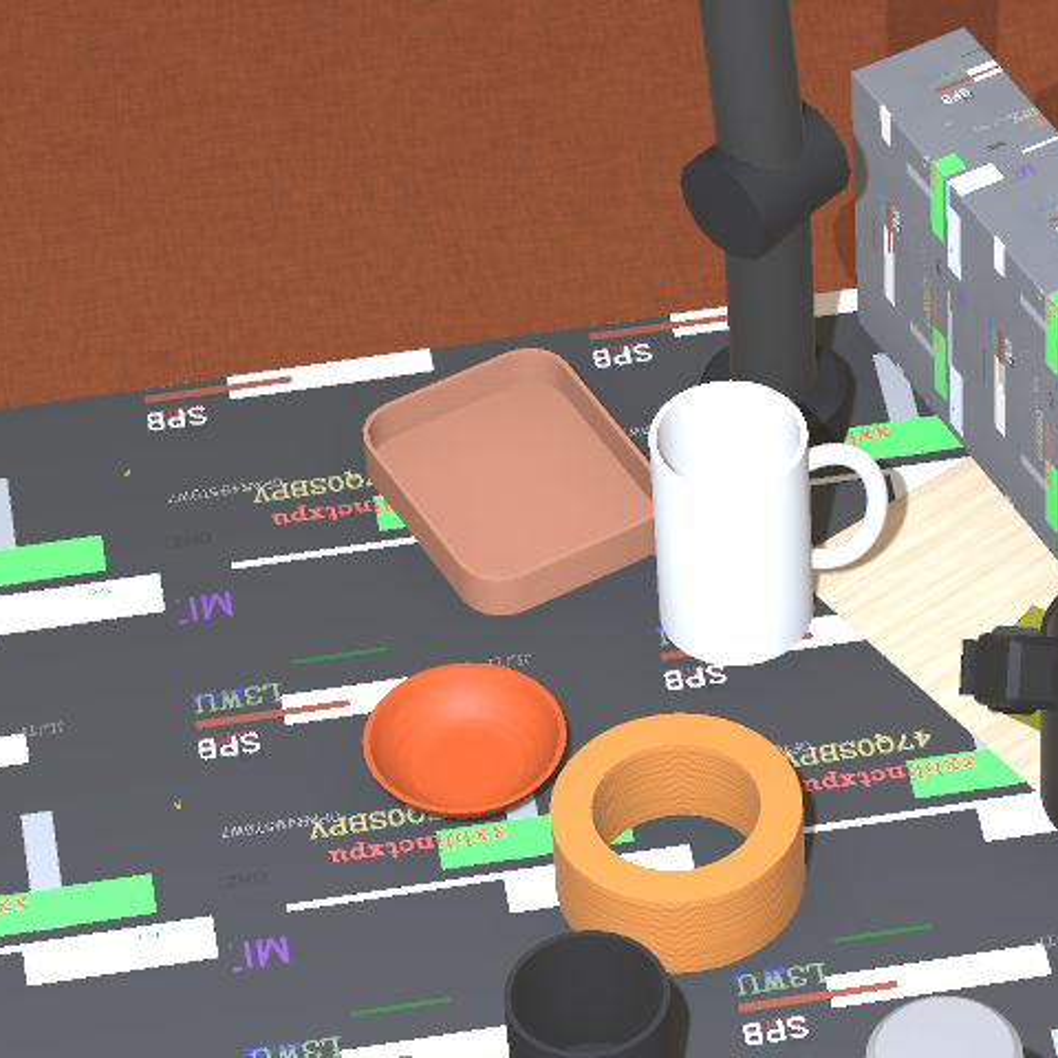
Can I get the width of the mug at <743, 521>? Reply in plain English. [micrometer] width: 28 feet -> It looks closer to 0.4 feet, so I'd double-check that 28 feet.
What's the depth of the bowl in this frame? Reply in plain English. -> 10.3 feet, roughly.
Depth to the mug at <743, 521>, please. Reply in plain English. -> Looks like 10.2 feet.
